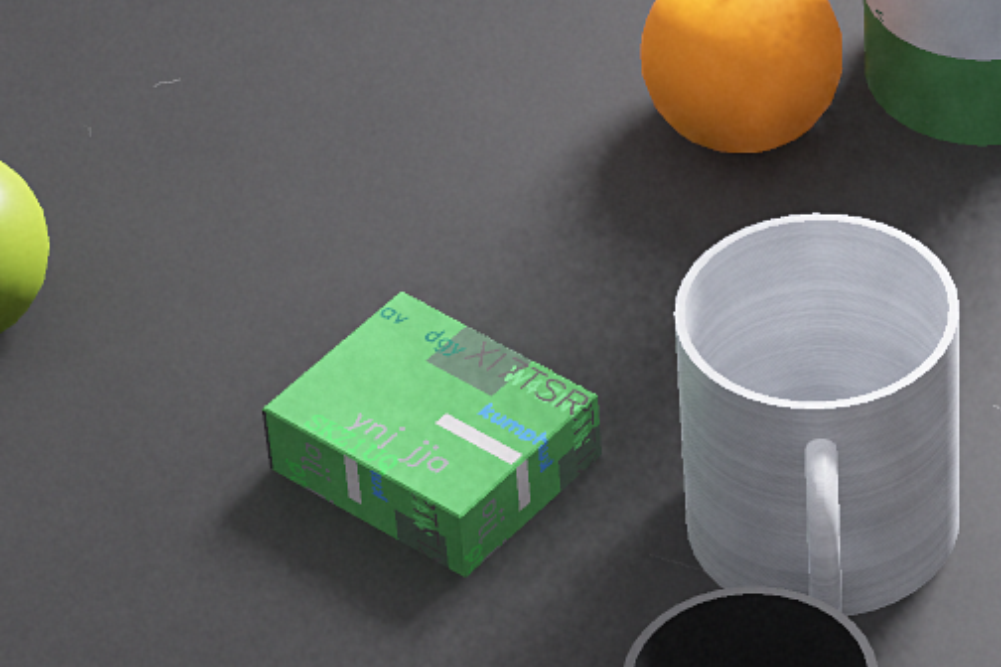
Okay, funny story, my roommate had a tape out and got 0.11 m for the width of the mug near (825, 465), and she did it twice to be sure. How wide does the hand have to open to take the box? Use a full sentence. Edge to edge, the box spans 0.11 m.
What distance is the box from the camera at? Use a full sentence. Seen from the camera, the box lies at a depth of 2.09 m.
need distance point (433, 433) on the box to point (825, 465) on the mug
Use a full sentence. The distance from point (433, 433) on the box to point (825, 465) on the mug is 0.2 m.
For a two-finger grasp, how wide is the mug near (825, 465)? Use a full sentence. Measured across, the mug near (825, 465) comes to 0.11 m.
